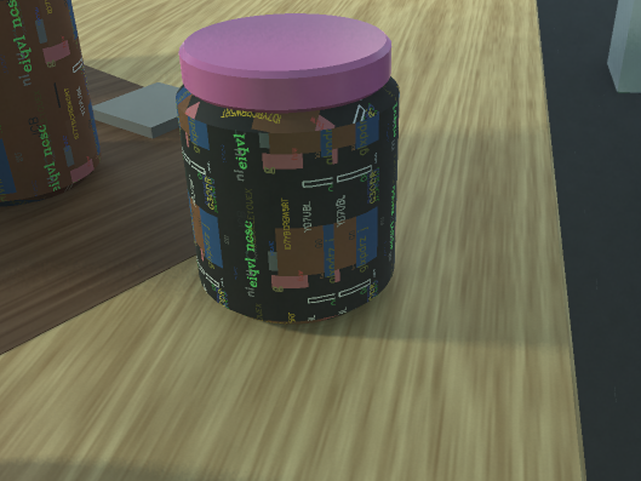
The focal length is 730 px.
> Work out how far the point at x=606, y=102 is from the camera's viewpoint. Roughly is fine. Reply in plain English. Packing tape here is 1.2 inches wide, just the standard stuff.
Looks like 91 inches.
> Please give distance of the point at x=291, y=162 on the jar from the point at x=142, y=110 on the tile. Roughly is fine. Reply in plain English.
The distance is about 10 inches.
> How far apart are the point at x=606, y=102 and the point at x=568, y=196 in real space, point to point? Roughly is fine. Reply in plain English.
Roughly 28 inches in a straight line.
